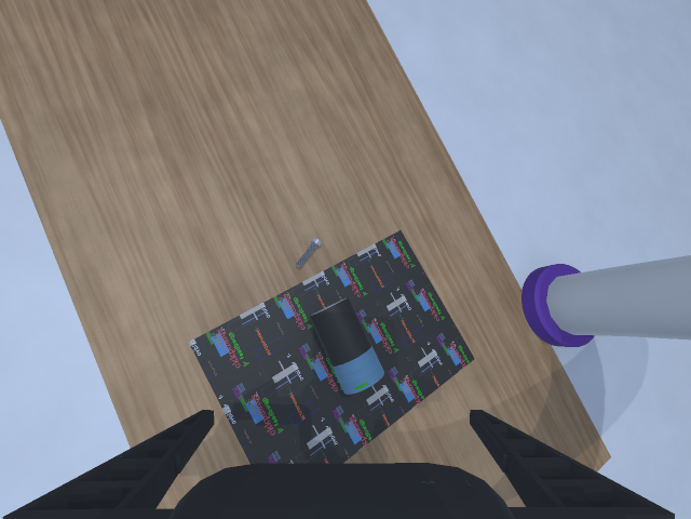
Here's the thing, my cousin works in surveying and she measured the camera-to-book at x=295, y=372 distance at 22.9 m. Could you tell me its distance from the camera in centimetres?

It looks closer to 22.9 centimetres, so I'd double-check that 22.9 m.

